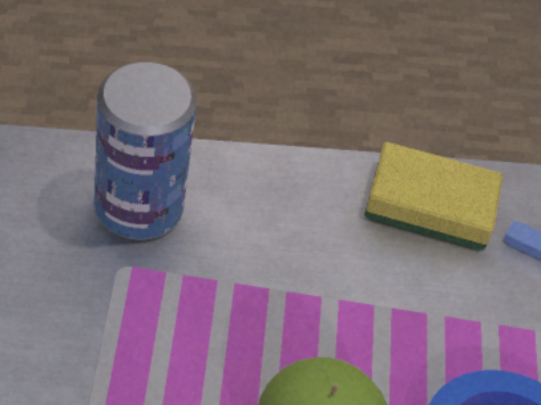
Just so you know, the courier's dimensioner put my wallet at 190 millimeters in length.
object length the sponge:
89 millimeters
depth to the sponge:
883 millimeters
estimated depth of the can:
803 millimeters
